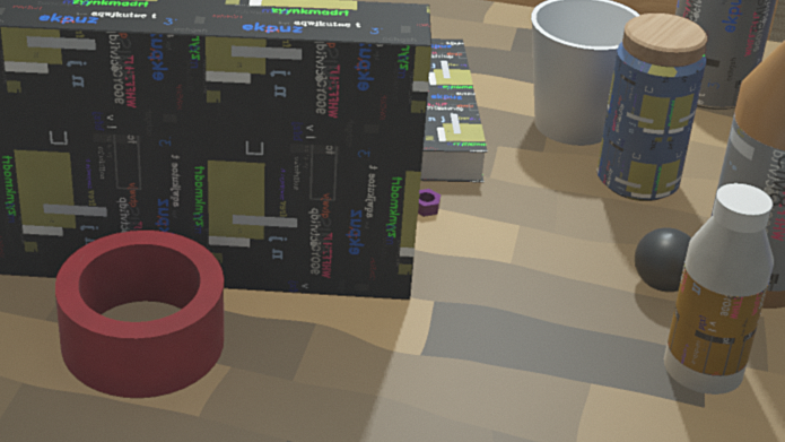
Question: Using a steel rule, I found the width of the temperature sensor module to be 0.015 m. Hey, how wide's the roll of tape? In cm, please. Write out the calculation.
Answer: Depth ≈ 78.7 cm
Endpoints: (58, 316), (223, 312)
Apparent size = √((223 - 58)² + (316 - 312)²) = 165 px
Focal length ≈ 1290 px
Physical size = depth × apparent size / focal length = 78.7 × 165 / 1290 = 10.1 cm
